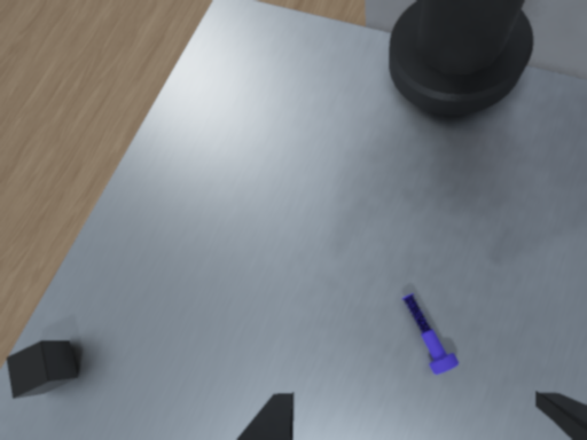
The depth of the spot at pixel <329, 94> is 296 mm.
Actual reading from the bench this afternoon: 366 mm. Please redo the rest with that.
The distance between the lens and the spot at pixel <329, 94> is 366 mm.
